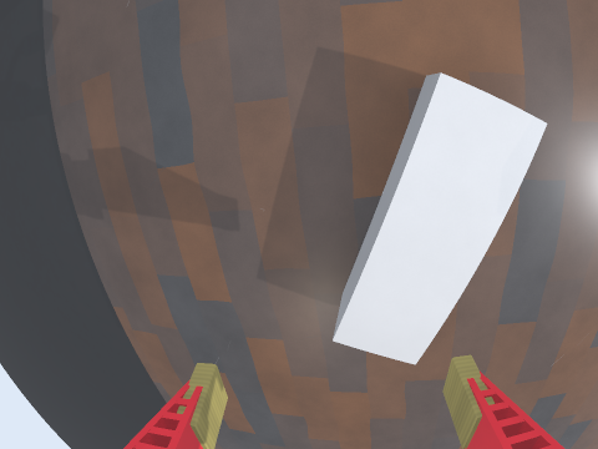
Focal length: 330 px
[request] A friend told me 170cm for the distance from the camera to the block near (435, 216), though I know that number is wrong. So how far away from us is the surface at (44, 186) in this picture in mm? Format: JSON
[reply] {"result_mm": 1192}
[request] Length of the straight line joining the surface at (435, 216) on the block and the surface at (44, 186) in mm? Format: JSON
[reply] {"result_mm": 1613}
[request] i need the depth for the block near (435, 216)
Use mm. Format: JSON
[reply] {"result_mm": 140}
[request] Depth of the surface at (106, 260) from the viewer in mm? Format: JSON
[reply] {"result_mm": 276}
